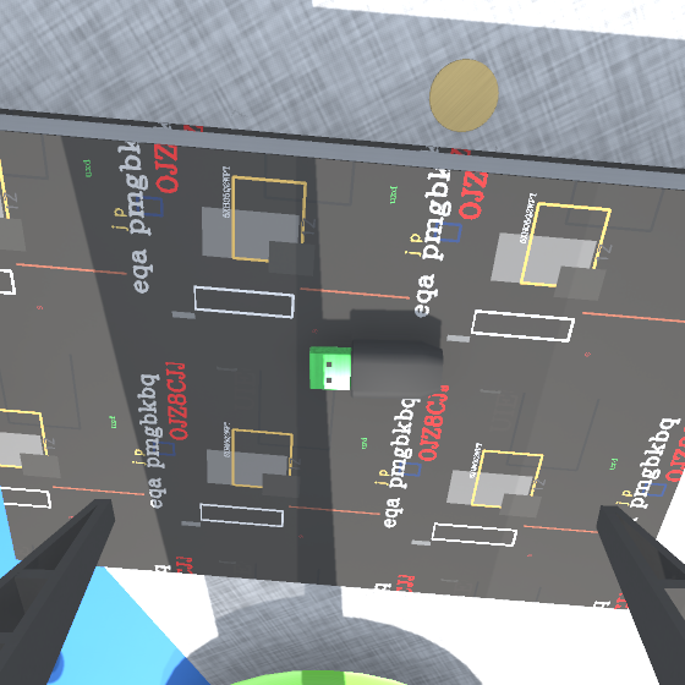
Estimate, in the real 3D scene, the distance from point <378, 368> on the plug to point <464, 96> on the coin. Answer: Close to 8.2cm.
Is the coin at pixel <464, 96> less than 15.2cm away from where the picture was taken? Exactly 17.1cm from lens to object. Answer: nope
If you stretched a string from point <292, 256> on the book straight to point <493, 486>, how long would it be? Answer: Straight line: 9.3cm.
